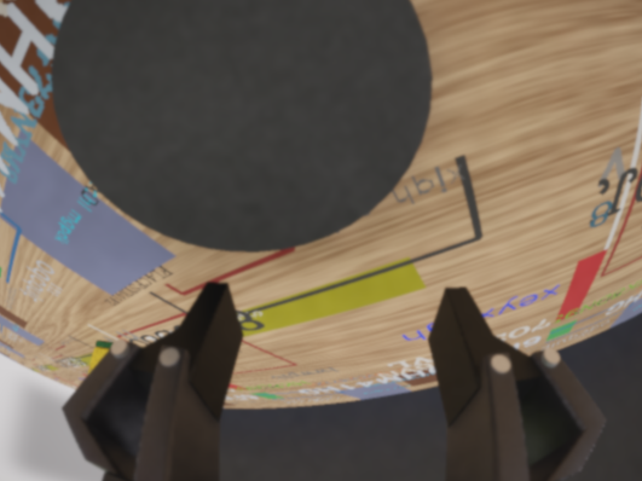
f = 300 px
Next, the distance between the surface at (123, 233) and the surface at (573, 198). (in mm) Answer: 167 millimeters
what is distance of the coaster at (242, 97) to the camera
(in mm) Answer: 57 millimeters
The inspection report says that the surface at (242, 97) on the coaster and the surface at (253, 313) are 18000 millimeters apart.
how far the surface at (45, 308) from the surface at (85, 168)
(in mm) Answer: 184 millimeters
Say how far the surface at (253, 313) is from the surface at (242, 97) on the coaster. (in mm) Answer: About 110 millimeters, going by the photo. Is 18000 millimeters a typo?
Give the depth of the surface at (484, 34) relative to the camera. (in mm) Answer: 47 millimeters
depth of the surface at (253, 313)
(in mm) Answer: 143 millimeters
